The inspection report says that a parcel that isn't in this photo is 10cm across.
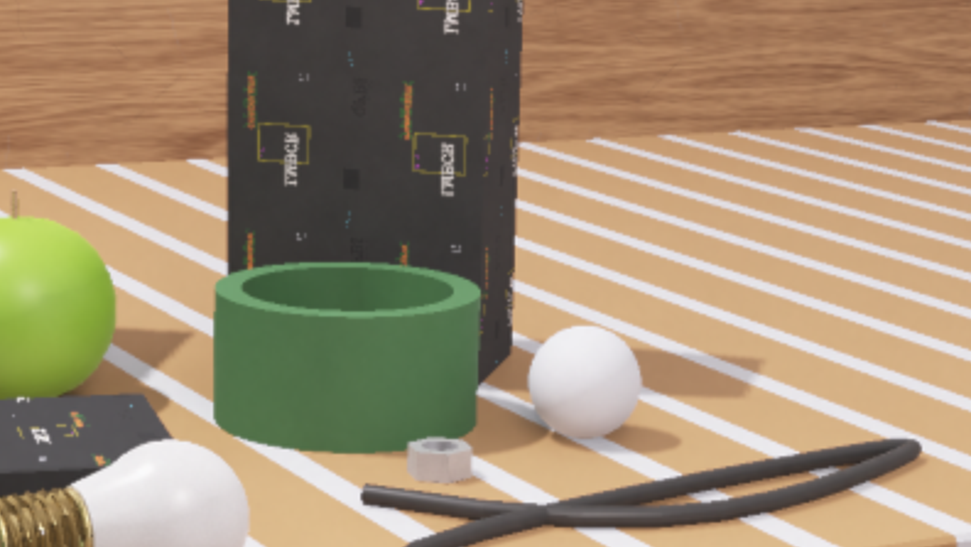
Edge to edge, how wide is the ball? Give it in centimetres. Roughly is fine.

About 4cm across.

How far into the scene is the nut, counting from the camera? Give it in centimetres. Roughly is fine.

Approximately 84cm.

